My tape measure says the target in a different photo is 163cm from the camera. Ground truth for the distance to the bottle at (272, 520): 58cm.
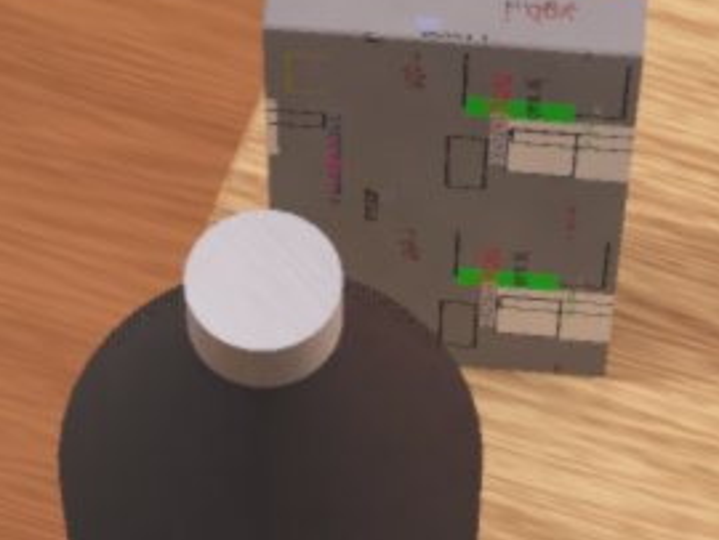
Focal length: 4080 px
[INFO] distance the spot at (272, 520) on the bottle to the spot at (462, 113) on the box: 15cm.
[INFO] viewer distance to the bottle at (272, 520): 58cm.
